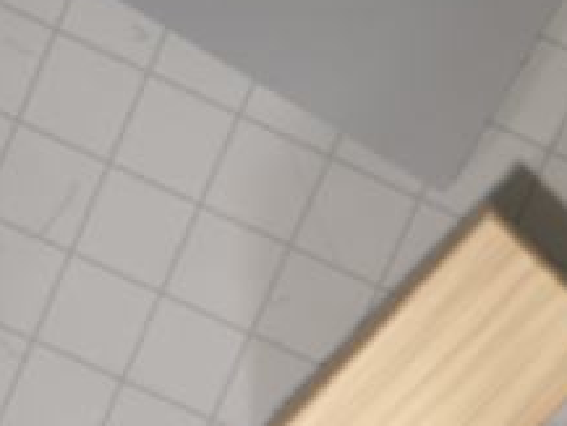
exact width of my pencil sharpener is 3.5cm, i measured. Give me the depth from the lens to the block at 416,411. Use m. 0.138 m.
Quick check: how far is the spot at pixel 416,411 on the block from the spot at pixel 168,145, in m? 0.055 m.
